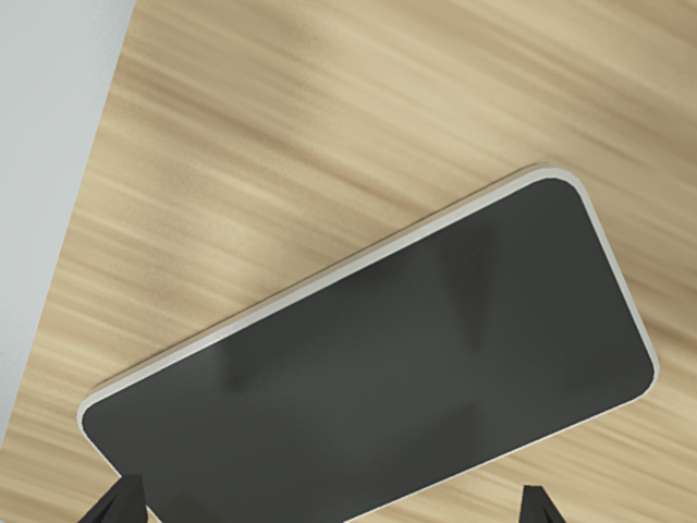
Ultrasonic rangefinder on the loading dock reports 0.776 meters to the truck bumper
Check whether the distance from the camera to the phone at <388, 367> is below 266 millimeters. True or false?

True.

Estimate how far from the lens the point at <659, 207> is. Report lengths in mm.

155 millimeters.

